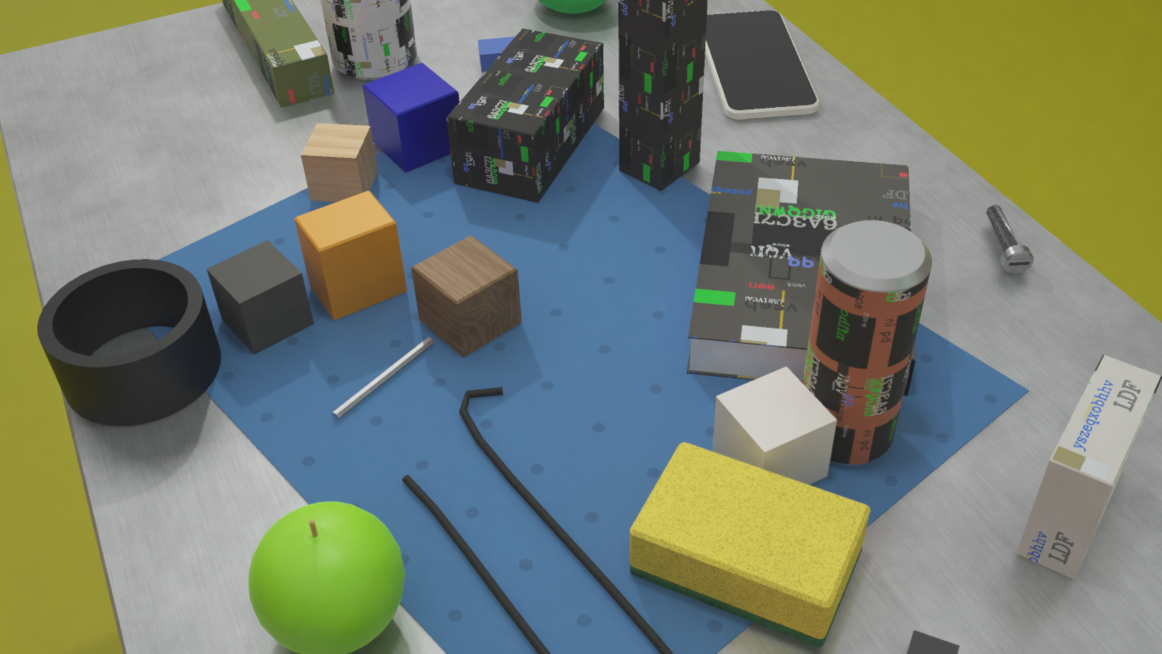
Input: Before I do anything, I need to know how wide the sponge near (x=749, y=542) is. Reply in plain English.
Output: Around 7.3 cm, I'd say.
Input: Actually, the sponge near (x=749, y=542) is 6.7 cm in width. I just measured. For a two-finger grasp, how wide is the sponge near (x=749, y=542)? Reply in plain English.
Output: 6.7 cm
